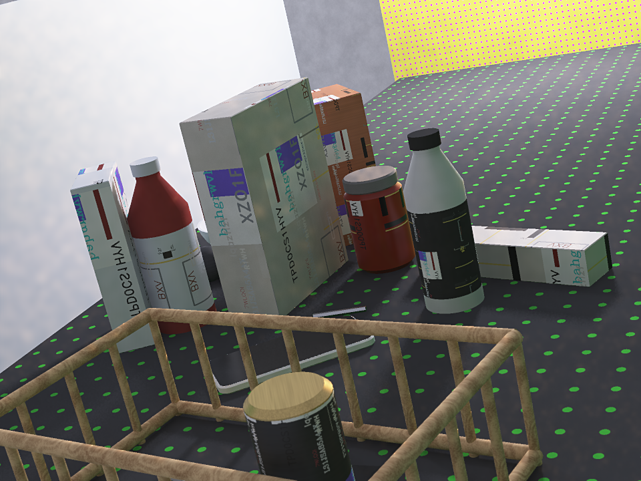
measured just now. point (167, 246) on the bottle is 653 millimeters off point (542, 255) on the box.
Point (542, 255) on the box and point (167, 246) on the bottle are 653 millimeters apart.
